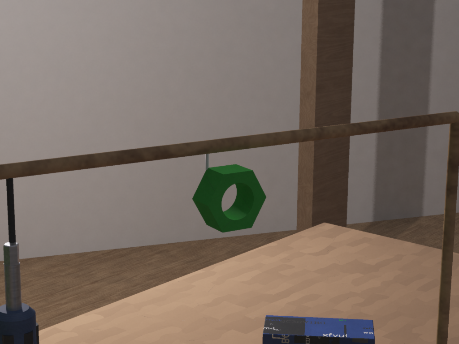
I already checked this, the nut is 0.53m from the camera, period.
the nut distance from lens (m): 0.53
